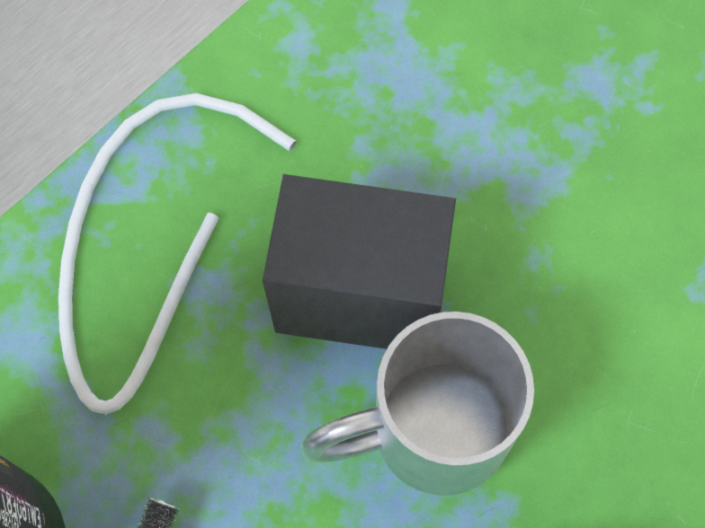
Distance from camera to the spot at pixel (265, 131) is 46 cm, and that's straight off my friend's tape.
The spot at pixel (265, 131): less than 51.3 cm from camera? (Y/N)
Y

